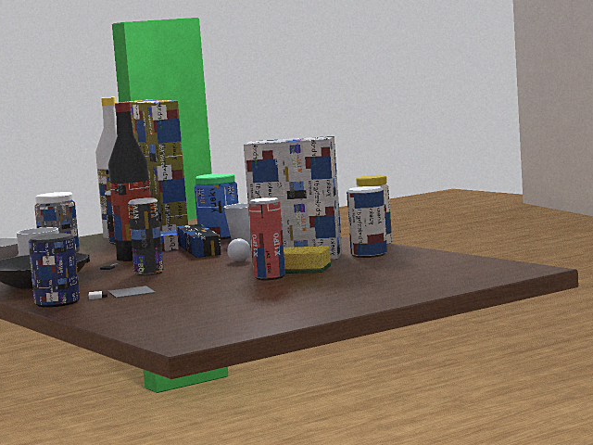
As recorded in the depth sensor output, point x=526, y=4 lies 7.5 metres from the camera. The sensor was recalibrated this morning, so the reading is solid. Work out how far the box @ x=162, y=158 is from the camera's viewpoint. Around 2.8 metres
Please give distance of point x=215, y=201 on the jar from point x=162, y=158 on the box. Around 0.18 metres
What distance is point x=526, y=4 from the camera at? 7.5 metres
